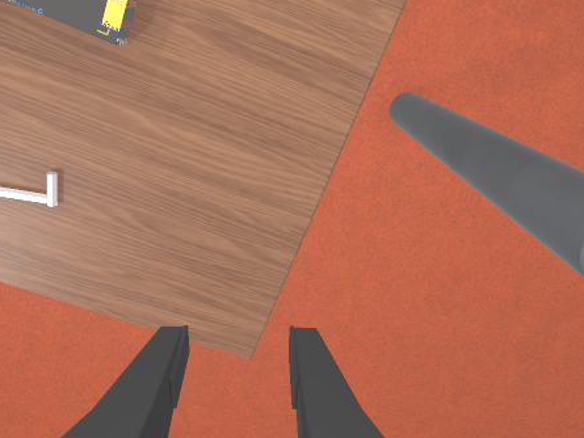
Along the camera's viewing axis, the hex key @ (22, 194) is 43 centimeters out.
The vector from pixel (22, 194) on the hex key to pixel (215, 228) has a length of 18 centimeters.
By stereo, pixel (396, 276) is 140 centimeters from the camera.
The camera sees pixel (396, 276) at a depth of 140 centimeters.
